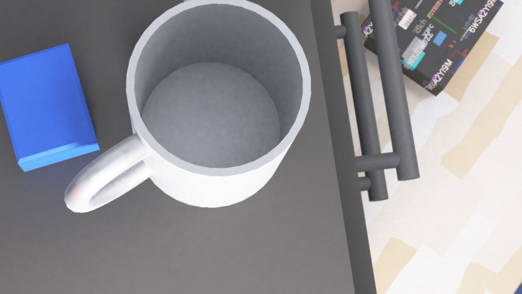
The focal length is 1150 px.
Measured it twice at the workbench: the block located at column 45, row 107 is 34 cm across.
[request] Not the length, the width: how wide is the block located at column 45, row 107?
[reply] About 34 millimetres, going by the photo. Is 34 cm a typo?
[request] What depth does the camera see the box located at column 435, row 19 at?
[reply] Around 930 millimetres.
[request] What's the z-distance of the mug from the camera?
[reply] Around 511 millimetres.
